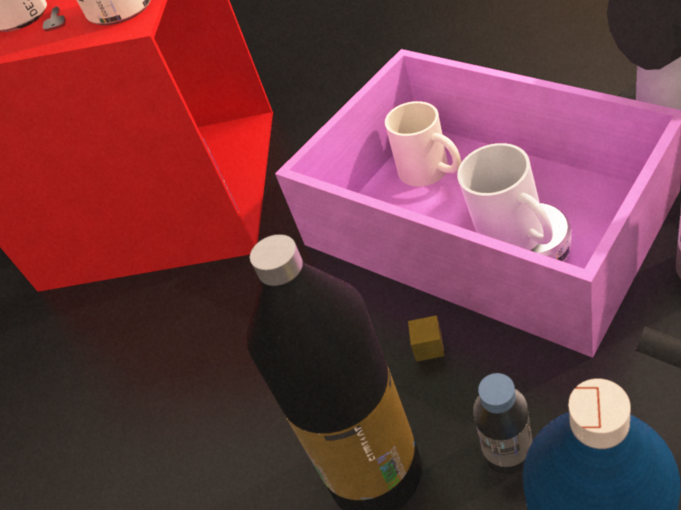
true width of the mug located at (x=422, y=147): 0.07 m
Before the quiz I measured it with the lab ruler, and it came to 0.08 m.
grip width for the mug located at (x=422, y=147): 0.08 m
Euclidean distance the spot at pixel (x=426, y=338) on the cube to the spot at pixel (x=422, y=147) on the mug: 0.31 m
